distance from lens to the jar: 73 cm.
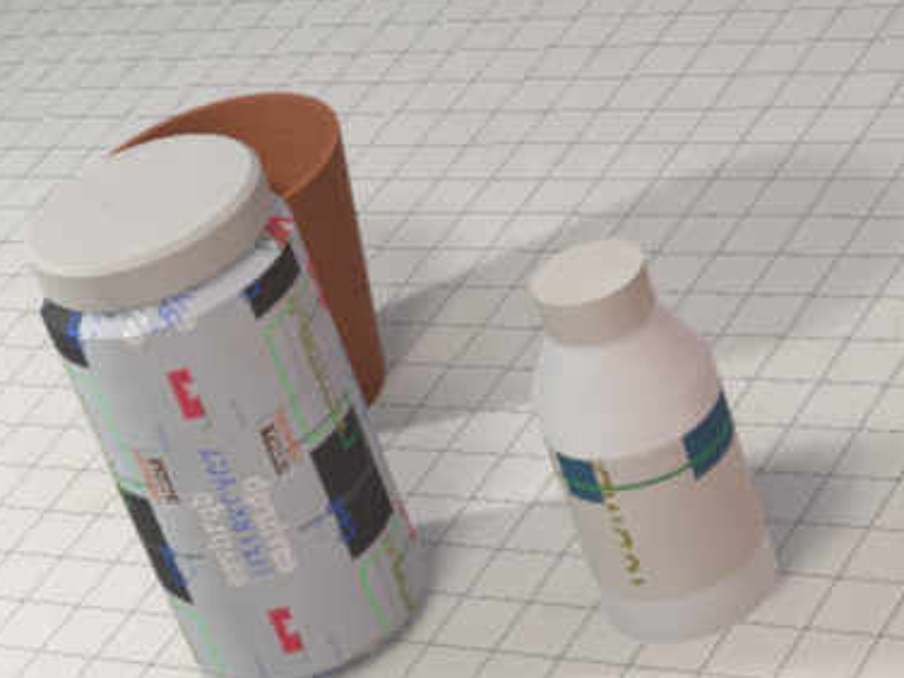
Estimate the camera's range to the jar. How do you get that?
Distance = 73.0 cm (your figure)
There's nothing to calculate: the depth is 73.0 cm.
